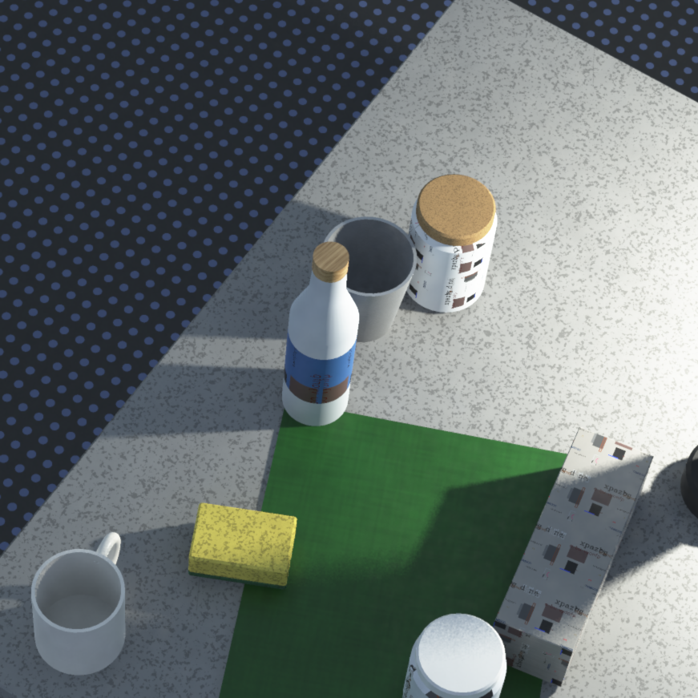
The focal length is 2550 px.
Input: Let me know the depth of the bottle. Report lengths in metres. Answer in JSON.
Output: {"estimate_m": 2.18}
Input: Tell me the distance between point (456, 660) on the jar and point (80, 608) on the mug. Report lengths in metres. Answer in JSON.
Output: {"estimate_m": 0.34}
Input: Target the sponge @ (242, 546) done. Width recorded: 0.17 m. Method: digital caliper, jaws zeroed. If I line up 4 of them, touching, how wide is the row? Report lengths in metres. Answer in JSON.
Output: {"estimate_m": 0.68}
